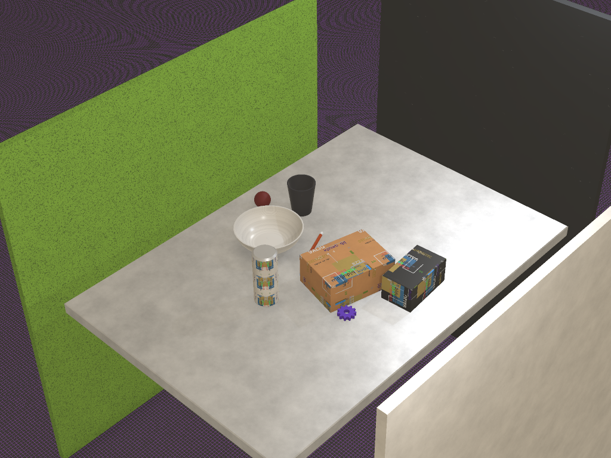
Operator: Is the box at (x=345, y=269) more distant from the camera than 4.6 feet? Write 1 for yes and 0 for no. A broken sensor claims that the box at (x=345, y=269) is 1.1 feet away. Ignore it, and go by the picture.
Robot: 1
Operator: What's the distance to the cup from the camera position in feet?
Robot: 7.8
